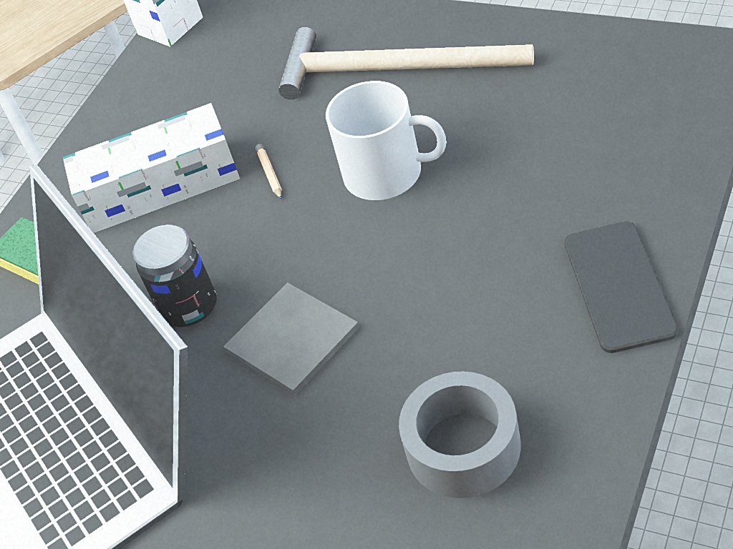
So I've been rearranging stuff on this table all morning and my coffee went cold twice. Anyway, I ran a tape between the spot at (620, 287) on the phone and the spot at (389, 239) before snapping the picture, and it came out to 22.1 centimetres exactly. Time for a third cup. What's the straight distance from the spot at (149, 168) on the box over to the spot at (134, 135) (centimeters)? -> About 5.3 centimetres
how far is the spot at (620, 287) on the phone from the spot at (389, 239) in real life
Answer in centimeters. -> 22.1 centimetres
